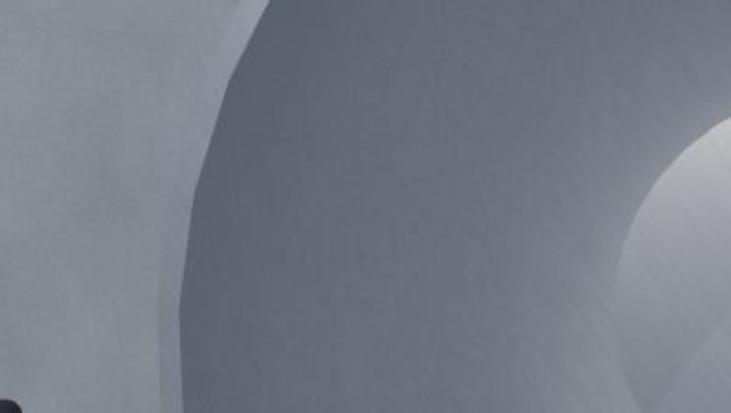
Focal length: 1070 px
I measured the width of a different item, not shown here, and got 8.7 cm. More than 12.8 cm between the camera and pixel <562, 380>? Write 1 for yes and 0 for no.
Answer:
1
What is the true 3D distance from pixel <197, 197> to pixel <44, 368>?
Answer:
About 8.7 cm.
